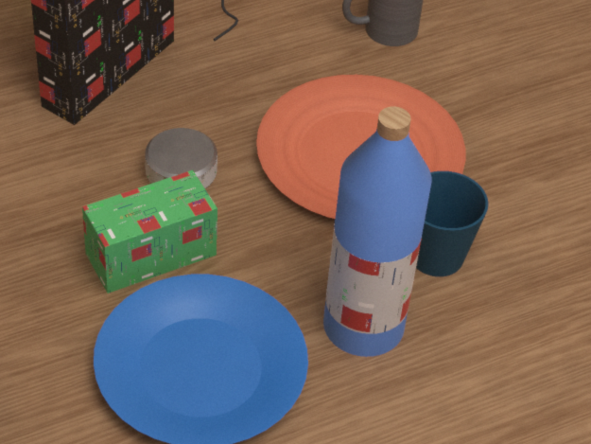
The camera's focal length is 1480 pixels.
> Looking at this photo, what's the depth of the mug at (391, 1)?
Somewhere near 1.87 meters.
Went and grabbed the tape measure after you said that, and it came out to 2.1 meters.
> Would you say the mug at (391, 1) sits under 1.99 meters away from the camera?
no
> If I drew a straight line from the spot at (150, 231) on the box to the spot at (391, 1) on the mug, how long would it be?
Straight line: 0.55 meters.
